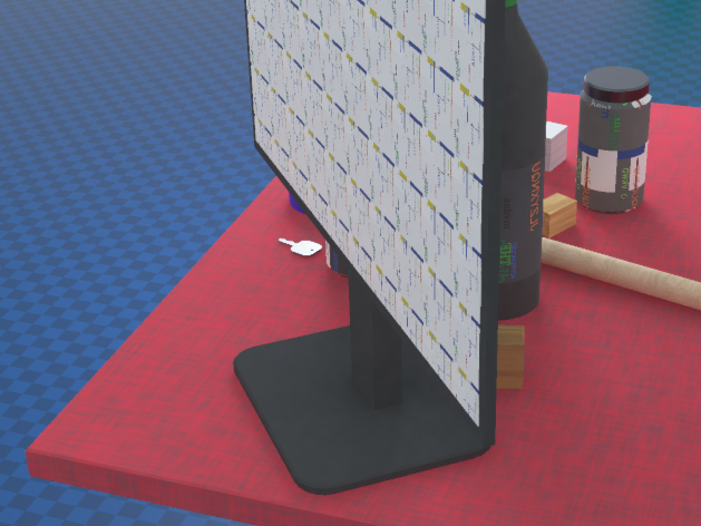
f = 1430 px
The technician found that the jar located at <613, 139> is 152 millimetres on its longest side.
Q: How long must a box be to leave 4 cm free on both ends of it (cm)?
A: 23.2
